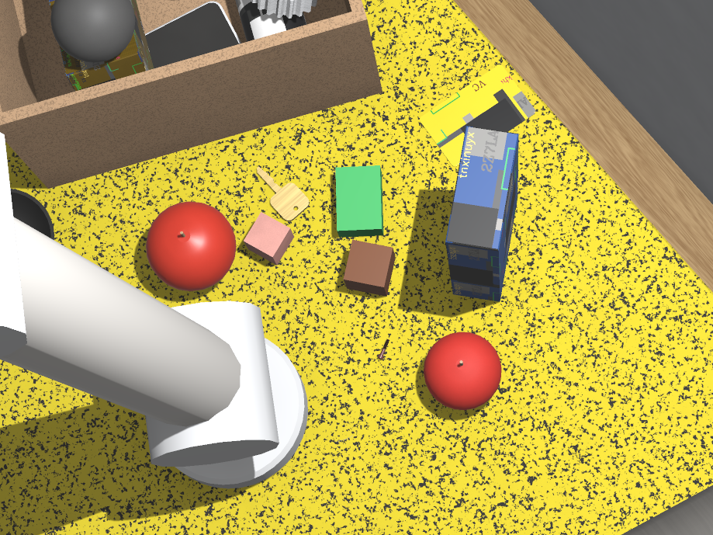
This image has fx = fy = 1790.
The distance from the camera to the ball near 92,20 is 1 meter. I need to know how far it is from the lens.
1 meter

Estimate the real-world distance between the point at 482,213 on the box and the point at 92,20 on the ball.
0.25 meters

